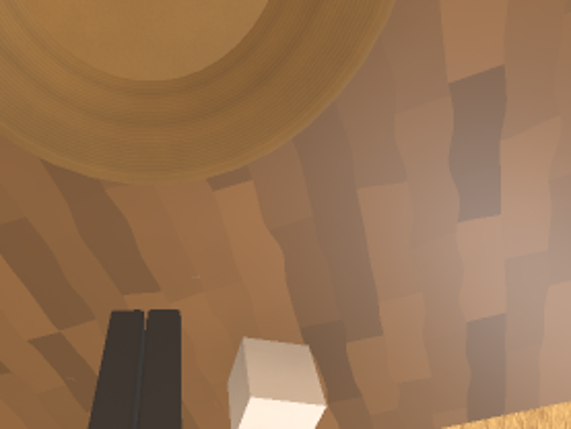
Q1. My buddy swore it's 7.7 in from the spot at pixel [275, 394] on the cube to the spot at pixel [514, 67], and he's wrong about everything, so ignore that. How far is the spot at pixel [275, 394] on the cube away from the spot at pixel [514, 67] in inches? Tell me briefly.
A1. Close to 6.7 in.

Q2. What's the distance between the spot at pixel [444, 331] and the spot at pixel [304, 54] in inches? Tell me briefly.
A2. About 6.9 in apart.

